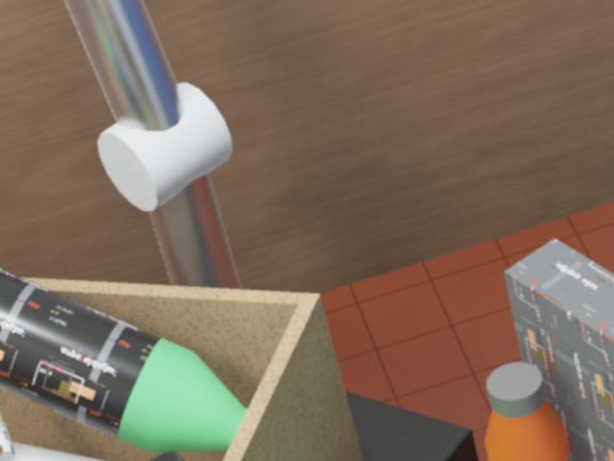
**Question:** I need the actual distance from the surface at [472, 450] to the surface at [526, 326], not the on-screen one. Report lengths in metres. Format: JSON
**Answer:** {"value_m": 0.13}

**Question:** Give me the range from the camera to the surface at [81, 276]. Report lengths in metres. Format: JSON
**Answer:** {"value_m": 1.7}

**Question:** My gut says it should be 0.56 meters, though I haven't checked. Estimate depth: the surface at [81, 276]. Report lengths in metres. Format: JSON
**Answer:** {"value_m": 1.7}

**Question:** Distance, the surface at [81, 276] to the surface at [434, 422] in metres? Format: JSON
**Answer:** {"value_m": 0.34}

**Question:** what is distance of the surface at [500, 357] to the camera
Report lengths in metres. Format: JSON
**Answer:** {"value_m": 1.55}

